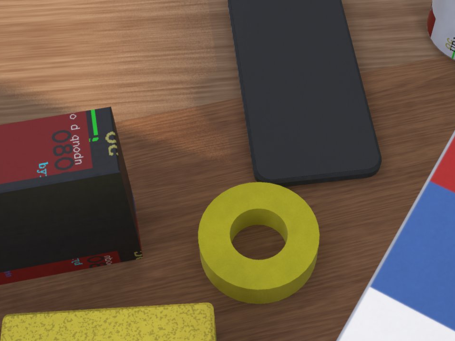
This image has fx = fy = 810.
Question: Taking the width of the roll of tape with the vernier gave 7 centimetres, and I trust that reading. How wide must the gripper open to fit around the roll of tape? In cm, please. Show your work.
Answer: Actual span ~ 7.0 cm (as stated)
There's nothing to calculate: the width is 7.0 cm.
